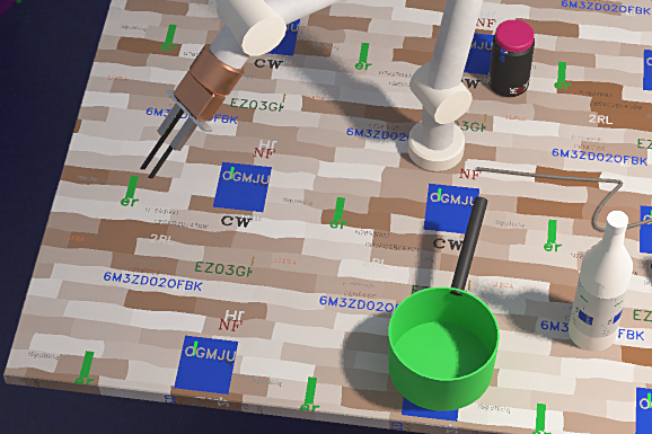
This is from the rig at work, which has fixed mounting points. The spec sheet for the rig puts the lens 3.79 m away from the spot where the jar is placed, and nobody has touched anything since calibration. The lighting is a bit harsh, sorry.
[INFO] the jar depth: 3.79 m
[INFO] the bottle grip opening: 0.09 m
